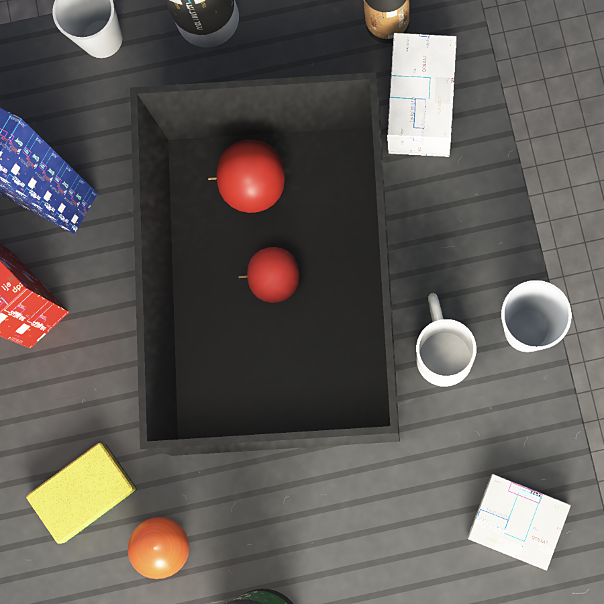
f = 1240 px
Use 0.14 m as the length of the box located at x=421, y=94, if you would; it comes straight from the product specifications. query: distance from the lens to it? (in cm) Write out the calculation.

True size ≈ 14.0 cm (your figure)
Edges: (418, 155), (424, 34)
Apparent size = √((424 − 418)² + (155 − 34)²) = 121 px
Distance from the camera = focal length × true size ÷ apparent size = 1240 × 14.0 ÷ 121 = 143.5 cm
